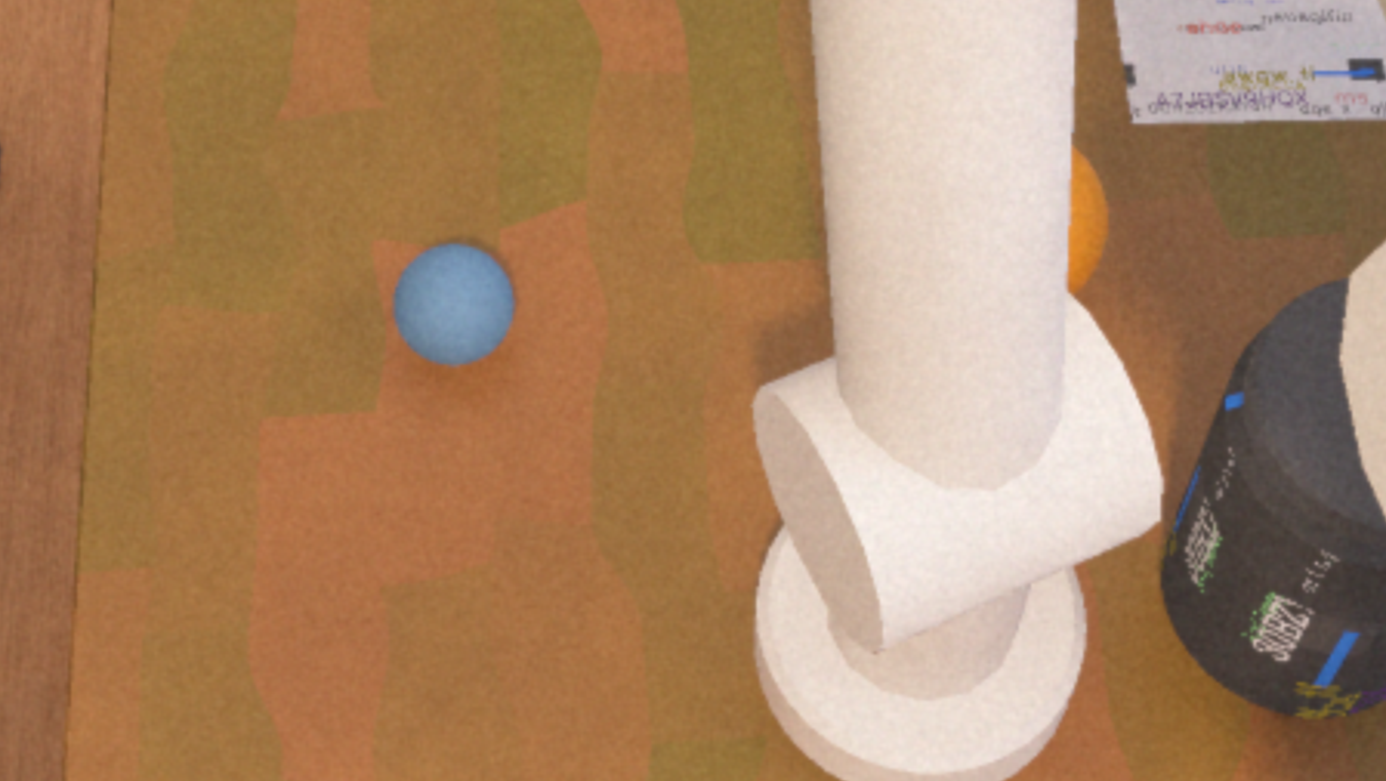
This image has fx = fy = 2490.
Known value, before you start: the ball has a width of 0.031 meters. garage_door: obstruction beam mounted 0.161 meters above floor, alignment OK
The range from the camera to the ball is 0.652 meters.
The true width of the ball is 0.031 meters.
